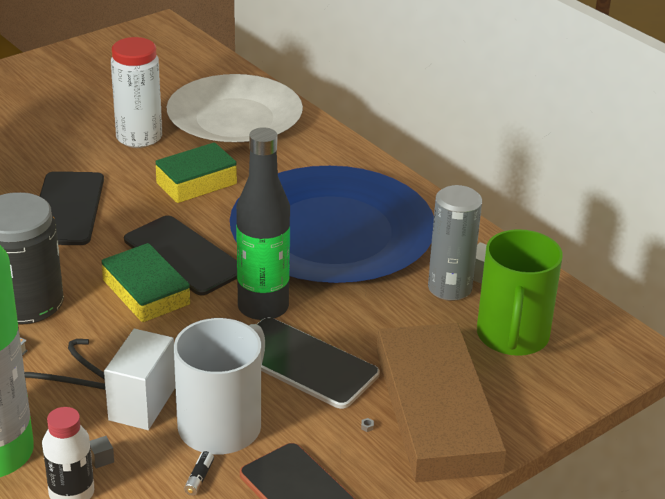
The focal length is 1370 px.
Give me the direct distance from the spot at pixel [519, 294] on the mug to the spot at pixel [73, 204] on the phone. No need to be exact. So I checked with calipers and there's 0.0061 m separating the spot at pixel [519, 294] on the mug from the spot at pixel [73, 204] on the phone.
Roughly 0.6 m. The 0.0061 m figure must have the wrong number or unit.
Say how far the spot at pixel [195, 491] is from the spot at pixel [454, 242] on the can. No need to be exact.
Estimated: 0.4 m.
